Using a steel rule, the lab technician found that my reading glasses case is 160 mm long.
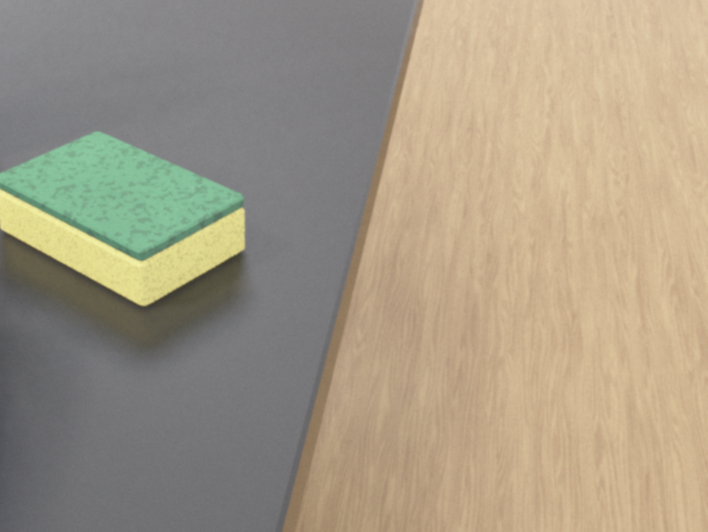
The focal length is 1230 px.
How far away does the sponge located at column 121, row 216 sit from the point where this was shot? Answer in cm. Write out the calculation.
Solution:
True span ≈ 11.1 cm
Endpoints: (10, 169), (220, 262)
Span in the image = √((220 − 10)² + (262 − 169)²) = 230 px
Distance from the camera = focal length × true span / span in the image = 1230 × 11.1 / 230 = 59.4 cm
